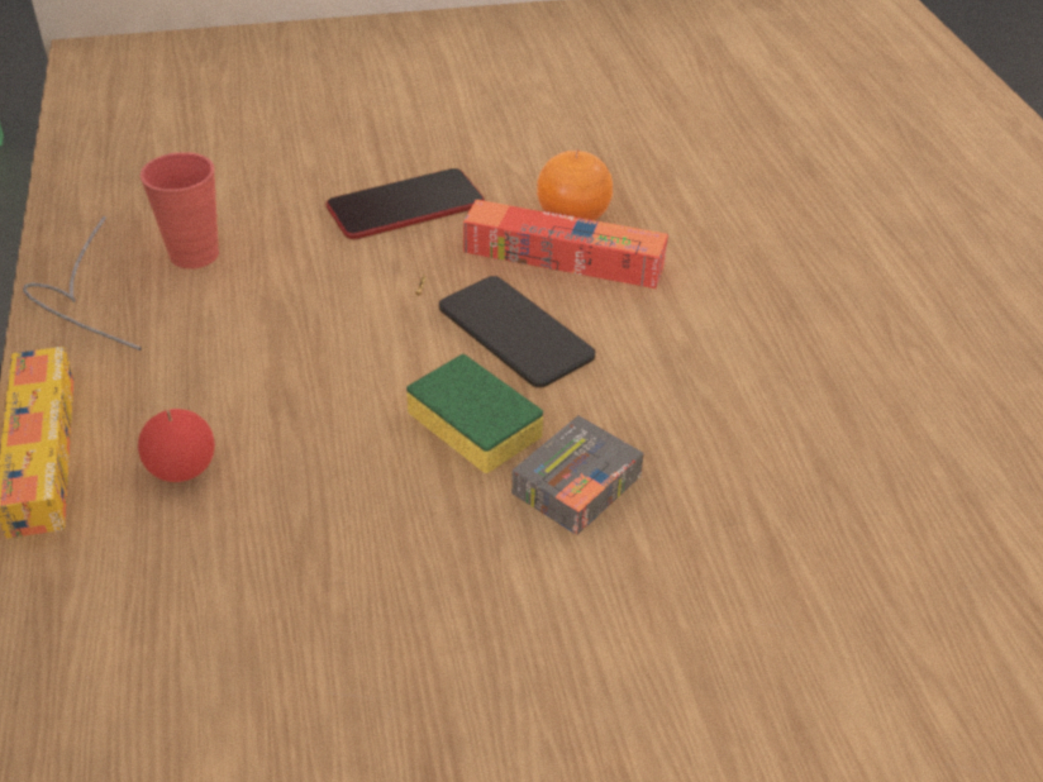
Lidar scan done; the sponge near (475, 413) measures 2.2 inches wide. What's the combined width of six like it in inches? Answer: Going by the figure you gave, it's 13.2 inches.
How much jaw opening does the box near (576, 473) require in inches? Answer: 2.7 inches wide.
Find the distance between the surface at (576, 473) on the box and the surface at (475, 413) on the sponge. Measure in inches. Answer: I get 3.1 inches.
